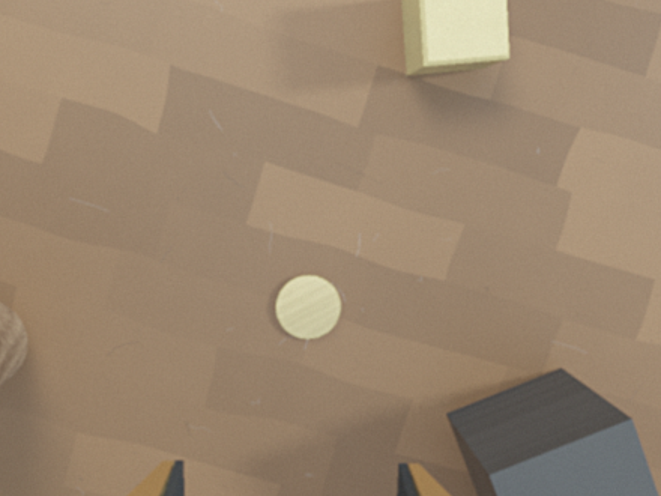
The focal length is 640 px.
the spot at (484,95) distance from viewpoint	23.1 cm.
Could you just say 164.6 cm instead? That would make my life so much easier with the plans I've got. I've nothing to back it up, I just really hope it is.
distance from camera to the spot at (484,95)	23.1 cm.
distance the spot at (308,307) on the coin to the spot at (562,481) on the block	9.8 cm.
